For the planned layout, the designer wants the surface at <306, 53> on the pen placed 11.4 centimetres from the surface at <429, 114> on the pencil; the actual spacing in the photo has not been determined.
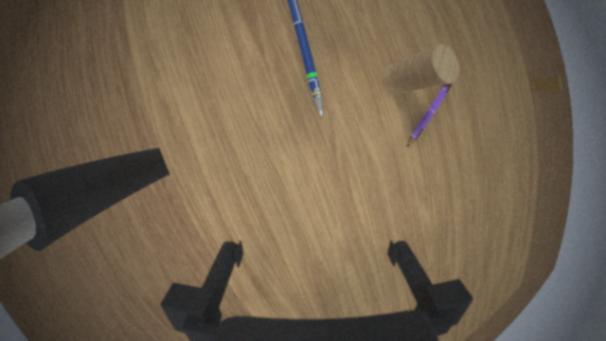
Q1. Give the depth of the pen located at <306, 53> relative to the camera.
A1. about 17.4 centimetres

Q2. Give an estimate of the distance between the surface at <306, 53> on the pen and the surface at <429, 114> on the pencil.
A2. about 13.5 centimetres

